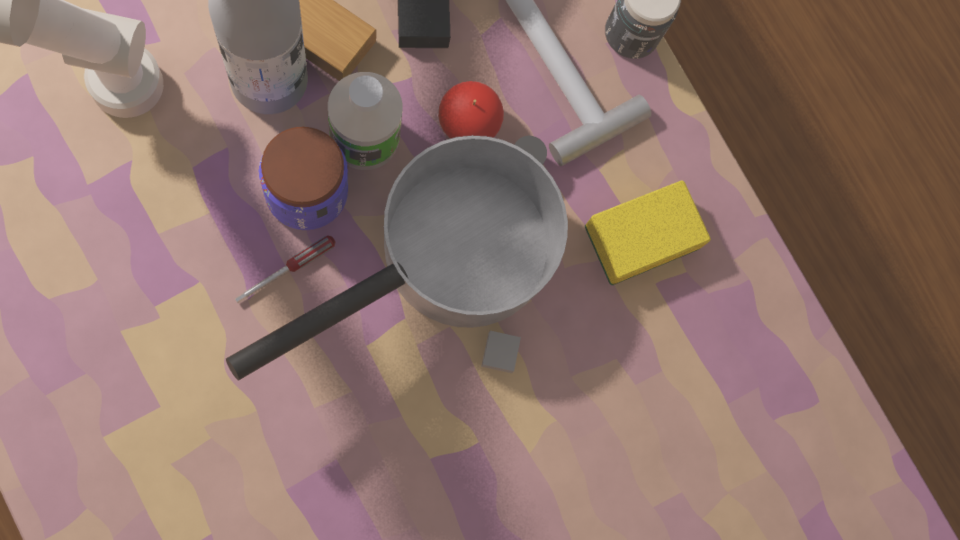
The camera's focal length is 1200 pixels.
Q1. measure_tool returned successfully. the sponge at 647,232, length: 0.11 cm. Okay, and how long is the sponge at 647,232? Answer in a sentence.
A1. I think there's been a mix-up: it looks like 0.111 m, not 0.11 cm.

